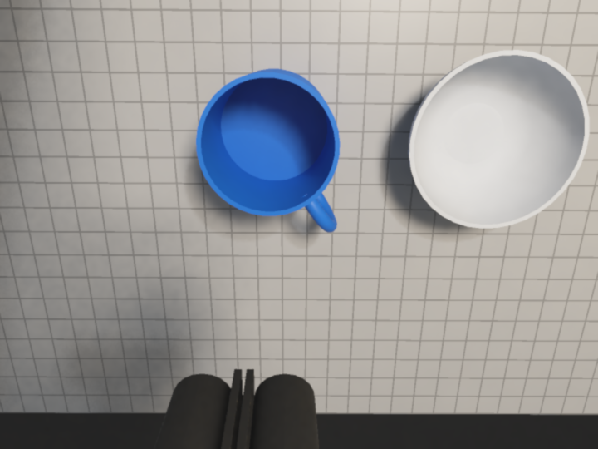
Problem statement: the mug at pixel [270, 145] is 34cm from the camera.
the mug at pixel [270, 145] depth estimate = 34cm.
